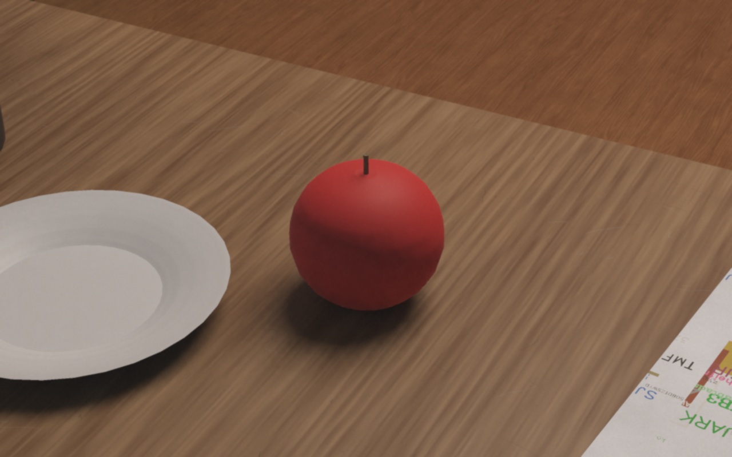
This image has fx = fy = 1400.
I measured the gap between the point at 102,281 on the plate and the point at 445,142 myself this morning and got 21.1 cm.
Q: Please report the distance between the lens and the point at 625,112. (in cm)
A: The depth of the point at 625,112 is 225.5 cm.
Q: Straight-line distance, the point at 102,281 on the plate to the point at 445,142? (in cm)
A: From the point at 102,281 on the plate to the point at 445,142 it is 21.1 cm.
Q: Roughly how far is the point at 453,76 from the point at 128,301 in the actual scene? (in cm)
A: The segment joining the point at 453,76 and the point at 128,301 has a length of 177.2 cm.
